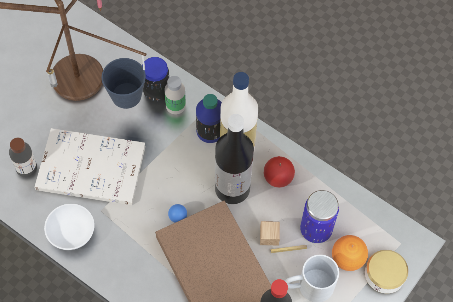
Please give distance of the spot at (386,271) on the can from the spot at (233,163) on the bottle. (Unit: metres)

about 0.39 m

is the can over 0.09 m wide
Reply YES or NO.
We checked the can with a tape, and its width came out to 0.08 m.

NO

